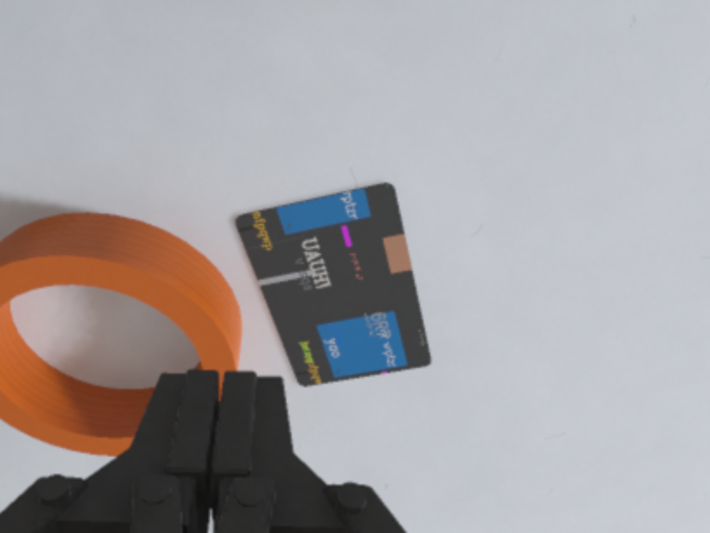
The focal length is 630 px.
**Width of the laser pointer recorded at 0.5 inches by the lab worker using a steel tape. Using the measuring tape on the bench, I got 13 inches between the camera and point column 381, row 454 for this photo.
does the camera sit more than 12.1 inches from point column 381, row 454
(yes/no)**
yes

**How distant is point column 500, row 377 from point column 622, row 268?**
around 2.9 inches

